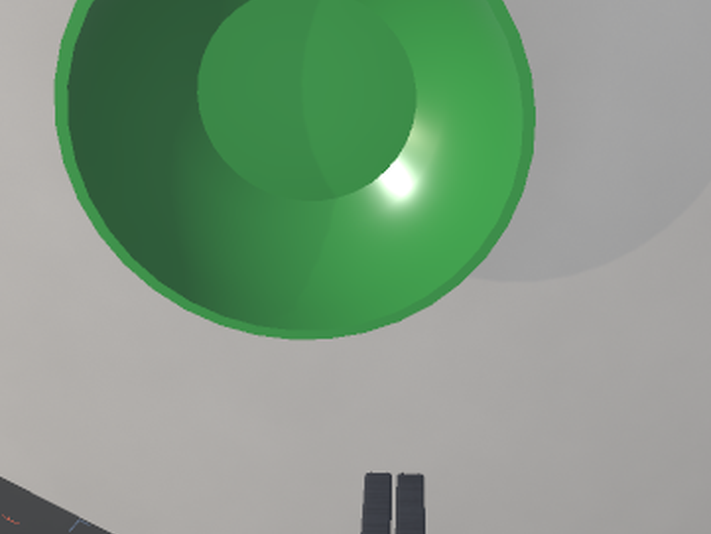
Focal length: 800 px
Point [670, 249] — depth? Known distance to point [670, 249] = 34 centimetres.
34 centimetres
